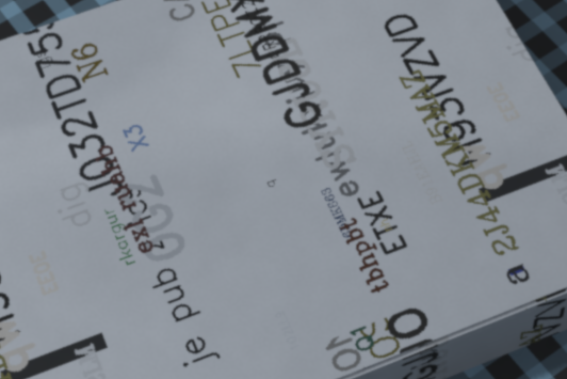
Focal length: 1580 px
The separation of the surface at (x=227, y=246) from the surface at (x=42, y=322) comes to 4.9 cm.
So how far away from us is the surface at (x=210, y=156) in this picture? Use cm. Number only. 40.7
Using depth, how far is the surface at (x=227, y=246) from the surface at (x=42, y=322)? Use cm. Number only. 4.9
